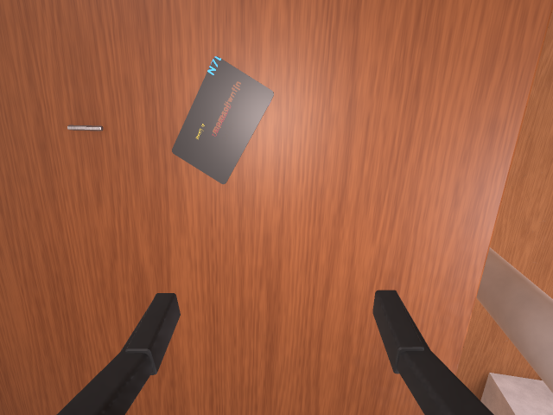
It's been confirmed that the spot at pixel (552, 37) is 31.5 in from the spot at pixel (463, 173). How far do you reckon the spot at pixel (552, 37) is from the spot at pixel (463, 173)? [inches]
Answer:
31.5 in
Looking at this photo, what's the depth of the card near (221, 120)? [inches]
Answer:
9.7 in
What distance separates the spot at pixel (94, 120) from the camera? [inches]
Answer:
10.5 in
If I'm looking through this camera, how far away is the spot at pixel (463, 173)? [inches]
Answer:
9 in
